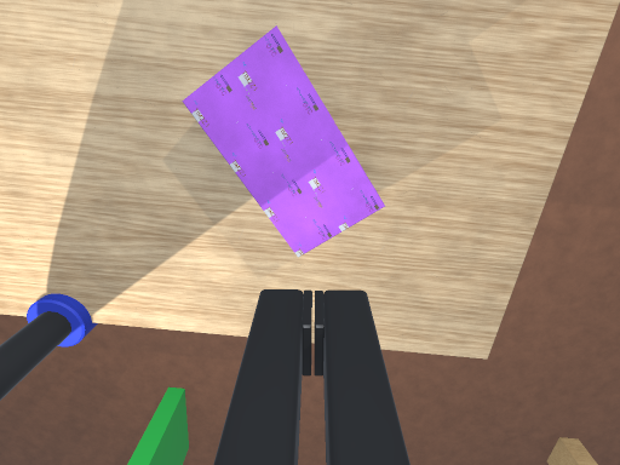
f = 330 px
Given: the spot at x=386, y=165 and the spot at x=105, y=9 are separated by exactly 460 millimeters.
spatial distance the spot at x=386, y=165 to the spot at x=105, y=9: 460 millimeters
